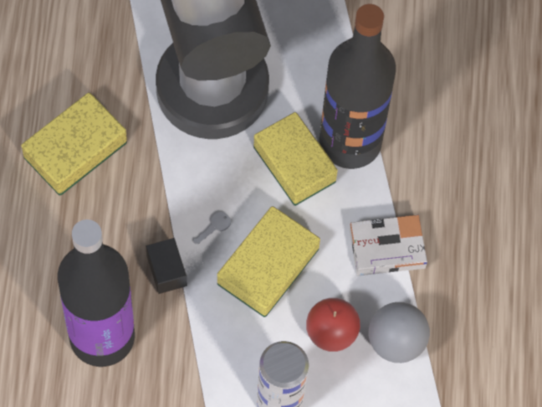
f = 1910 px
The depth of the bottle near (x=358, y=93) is 2.11 m.
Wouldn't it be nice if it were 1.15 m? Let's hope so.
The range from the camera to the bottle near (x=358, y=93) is 2.11 m.
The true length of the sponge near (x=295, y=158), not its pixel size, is 0.1 m.
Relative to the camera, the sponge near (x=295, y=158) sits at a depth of 2.25 m.
